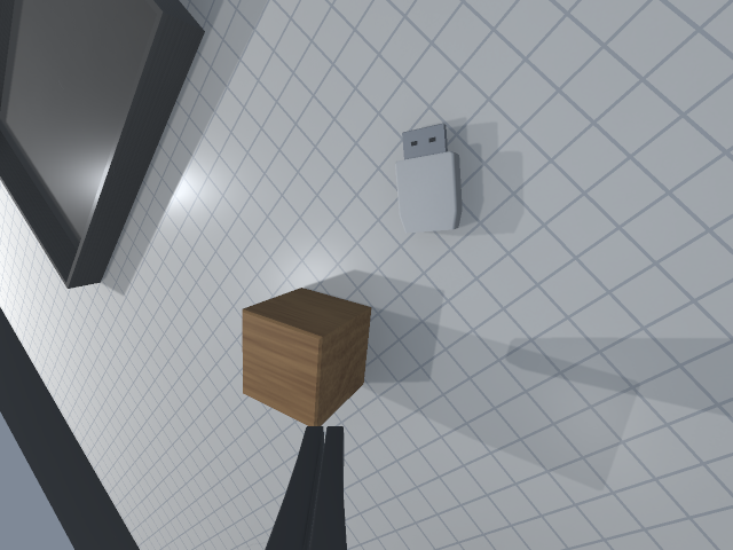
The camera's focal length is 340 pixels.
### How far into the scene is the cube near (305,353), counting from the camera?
about 11.4 centimeters

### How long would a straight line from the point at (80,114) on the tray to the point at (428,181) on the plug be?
about 22.5 centimeters

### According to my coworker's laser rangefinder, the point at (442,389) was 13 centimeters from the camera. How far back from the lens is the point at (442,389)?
13 centimeters

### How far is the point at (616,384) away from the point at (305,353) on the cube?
about 9.5 centimeters

